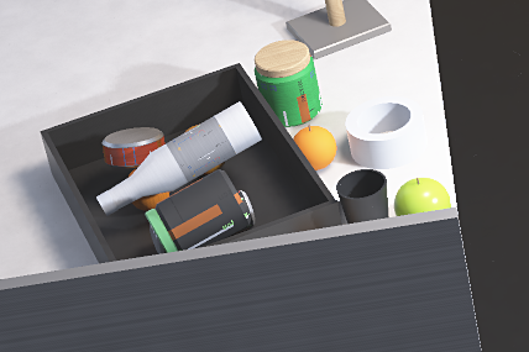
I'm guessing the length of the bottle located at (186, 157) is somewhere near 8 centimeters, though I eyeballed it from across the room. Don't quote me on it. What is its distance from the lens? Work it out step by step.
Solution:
True span: about 23.1 cm
Opposite edges: (101, 206), (251, 120)
Apparent span = sqrt((251 - 101)^2 + (206 - 120)^2) = 173 px
Focal length: about 2510 px
Distance = focal length * true span / apparent span = 2510 * 23.1 / 173 = 335.2 cm
